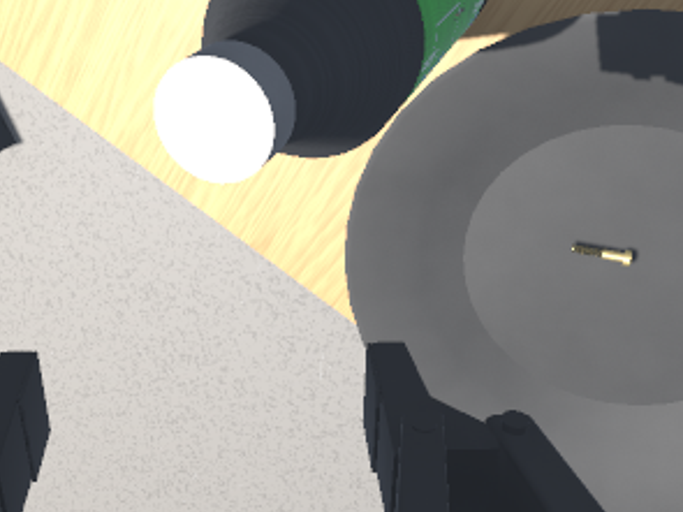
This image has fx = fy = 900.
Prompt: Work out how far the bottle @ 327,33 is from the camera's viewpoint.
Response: around 218 millimeters

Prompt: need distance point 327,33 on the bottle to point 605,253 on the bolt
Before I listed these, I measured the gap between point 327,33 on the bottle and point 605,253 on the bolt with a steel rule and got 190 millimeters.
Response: 190 millimeters

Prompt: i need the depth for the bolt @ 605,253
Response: around 361 millimeters

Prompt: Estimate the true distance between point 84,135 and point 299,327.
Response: around 140 millimeters

